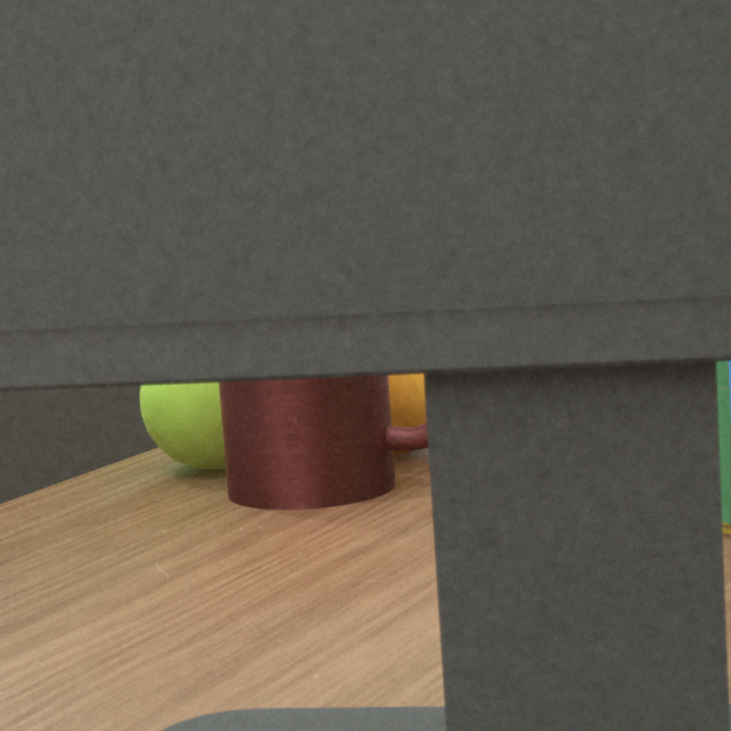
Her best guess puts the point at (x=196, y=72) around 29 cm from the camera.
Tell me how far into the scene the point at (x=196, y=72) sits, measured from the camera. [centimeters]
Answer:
Approximately 31.4 cm
